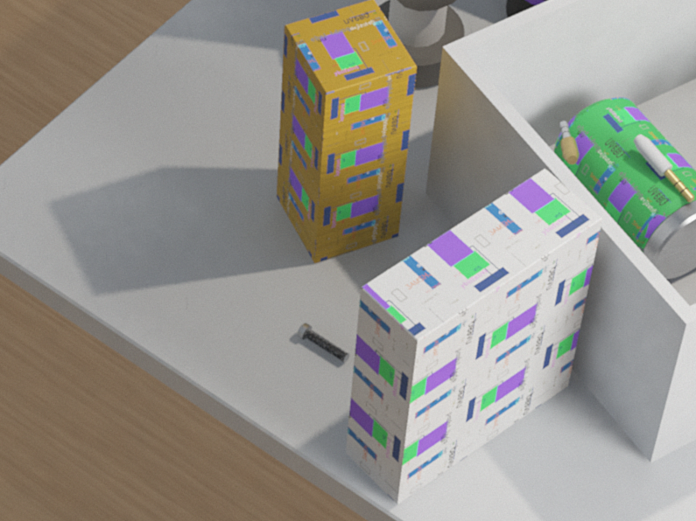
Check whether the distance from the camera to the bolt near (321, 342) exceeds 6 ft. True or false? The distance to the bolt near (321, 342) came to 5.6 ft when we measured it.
False
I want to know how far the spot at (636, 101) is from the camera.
6.1 ft
